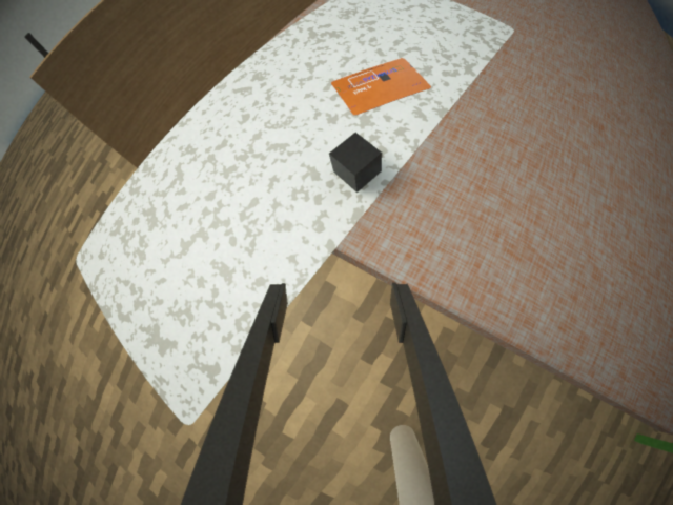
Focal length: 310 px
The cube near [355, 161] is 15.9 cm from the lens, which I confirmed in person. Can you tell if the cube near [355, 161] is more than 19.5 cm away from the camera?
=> no
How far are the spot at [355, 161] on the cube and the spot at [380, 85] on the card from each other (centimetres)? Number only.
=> 8.4
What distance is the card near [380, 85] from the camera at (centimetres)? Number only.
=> 19.8
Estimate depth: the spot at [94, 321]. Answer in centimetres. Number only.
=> 91.7
